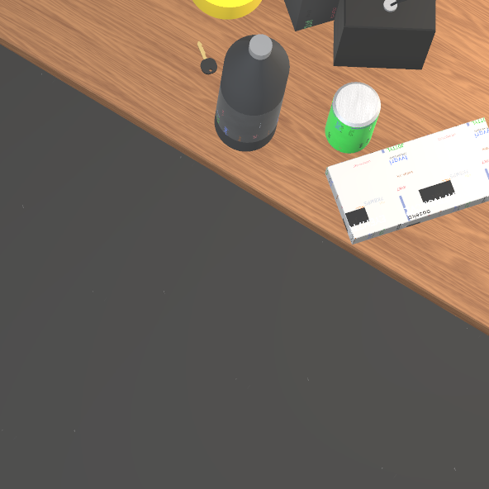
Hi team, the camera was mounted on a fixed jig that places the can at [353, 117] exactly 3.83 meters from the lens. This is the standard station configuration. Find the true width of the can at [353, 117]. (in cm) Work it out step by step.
Distance from the camera ≈ 383.0 cm (as stated)
Edges: (330, 110), (375, 125)
Size in pixels = sqrt((375 - 330)^2 + (125 - 110)^2) = 47 px
Focal length ≈ 2800 px
Physical size = distance from the camera * size in pixels / focal length = 383.0 * 47 / 2800 = 6.4 cm
